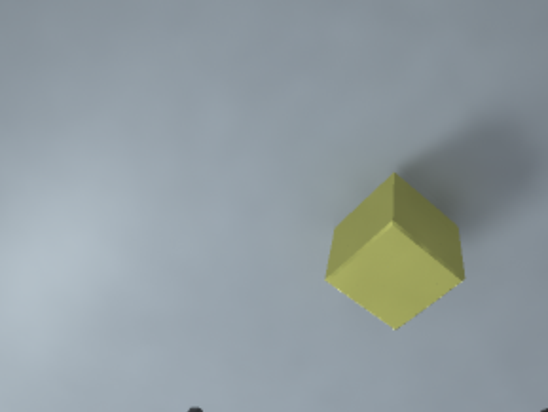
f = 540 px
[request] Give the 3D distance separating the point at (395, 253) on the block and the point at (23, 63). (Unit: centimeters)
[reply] About 16.4 cm.
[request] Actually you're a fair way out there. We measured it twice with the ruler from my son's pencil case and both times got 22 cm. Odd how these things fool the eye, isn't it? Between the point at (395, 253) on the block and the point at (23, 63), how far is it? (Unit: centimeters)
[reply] 22 cm.
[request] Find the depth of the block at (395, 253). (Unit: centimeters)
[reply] About 23 cm.
